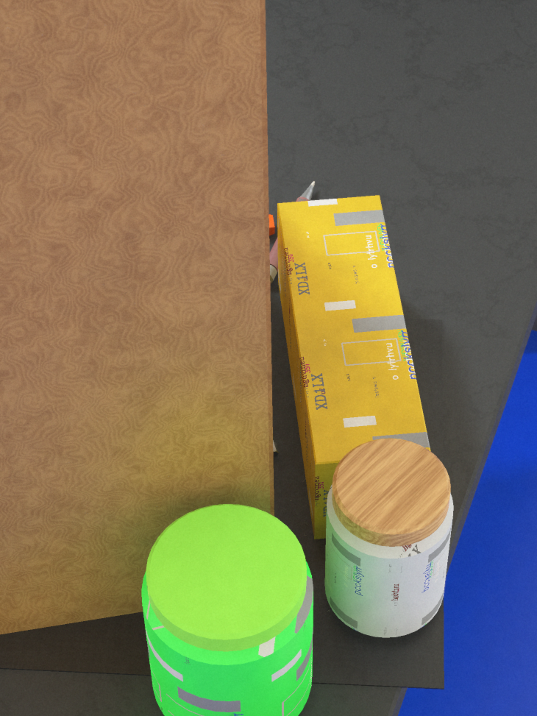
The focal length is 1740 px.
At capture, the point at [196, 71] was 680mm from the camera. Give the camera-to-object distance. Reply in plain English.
The depth is 680mm.
